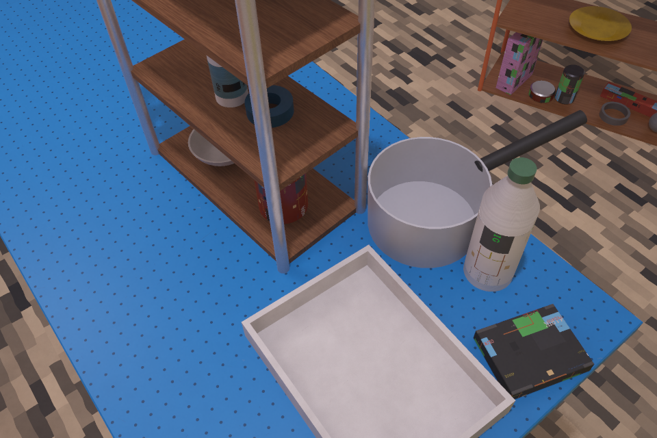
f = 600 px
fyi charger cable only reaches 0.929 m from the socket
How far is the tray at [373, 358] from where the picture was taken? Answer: approx. 0.765 m
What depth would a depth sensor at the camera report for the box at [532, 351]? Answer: approx. 0.747 m
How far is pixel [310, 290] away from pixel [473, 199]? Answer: approx. 0.288 m
